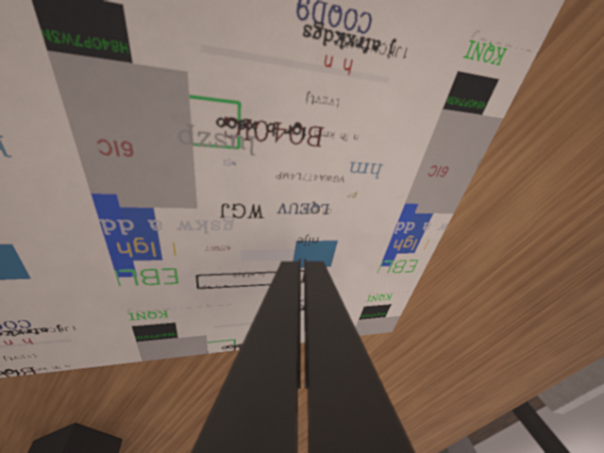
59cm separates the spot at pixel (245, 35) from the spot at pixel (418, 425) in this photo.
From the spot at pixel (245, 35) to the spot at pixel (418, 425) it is 59cm.
